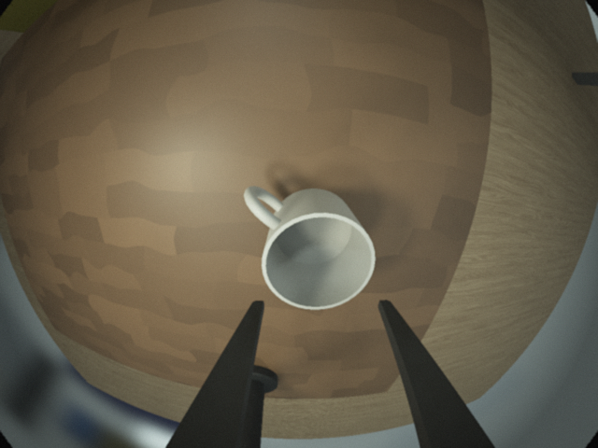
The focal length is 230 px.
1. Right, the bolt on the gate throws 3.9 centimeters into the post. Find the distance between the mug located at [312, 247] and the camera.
Estimated at 25.3 centimeters.
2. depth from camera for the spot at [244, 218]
Roughly 24.3 centimeters from the viewpoint.
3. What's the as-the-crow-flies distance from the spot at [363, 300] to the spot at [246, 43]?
Just about 34.1 centimeters.
